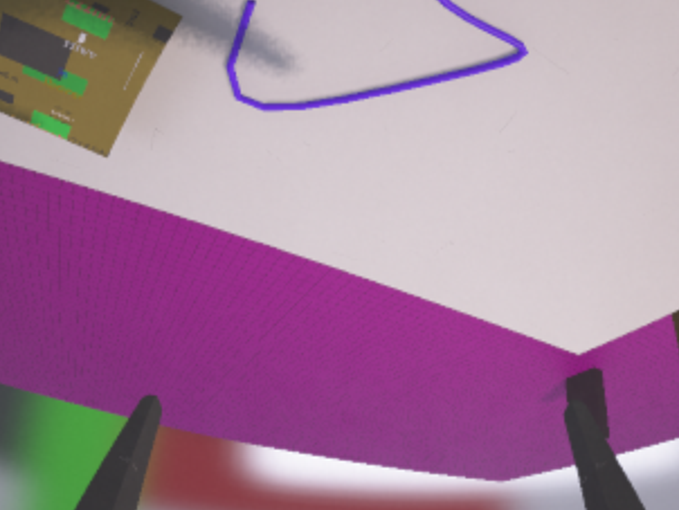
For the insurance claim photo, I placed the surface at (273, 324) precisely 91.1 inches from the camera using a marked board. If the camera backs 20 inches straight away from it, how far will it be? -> 111.1 inches
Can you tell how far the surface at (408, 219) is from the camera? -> Roughly 10.2 inches
